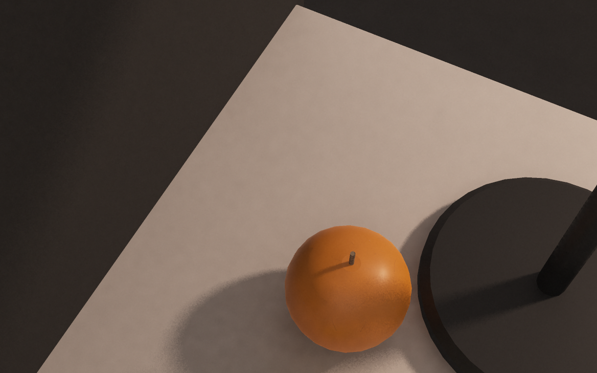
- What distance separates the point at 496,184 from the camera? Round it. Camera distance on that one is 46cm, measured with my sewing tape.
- 46cm
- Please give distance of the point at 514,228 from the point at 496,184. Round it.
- around 3cm
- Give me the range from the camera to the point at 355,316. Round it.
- around 38cm
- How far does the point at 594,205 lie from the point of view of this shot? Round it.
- around 35cm
